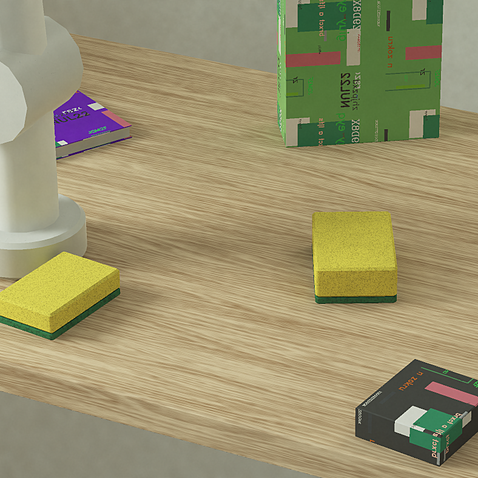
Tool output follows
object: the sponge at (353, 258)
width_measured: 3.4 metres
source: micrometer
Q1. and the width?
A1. It looks closer to 0.07 metres, so I'd double-check that 3.4 metres.

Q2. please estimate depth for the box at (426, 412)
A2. 1.65 metres from the camera.

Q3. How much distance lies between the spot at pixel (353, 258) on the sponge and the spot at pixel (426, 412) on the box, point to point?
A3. roughly 0.23 metres

